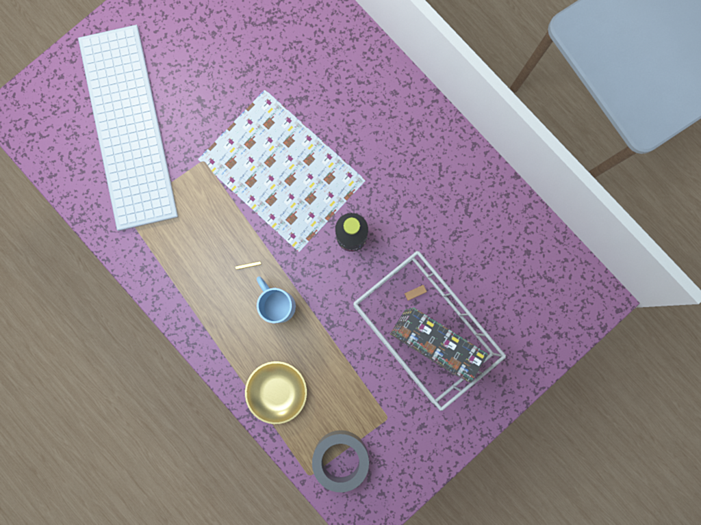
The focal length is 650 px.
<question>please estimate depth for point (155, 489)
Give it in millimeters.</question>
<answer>Its depth is about 2064 mm.</answer>
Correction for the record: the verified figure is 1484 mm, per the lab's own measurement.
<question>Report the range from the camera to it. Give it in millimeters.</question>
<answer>According to the information above, 1484 mm.</answer>
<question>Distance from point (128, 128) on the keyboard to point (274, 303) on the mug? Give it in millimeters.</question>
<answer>It comes to 352 mm.</answer>
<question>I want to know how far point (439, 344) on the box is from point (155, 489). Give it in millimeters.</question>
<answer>Straight line: 947 mm.</answer>
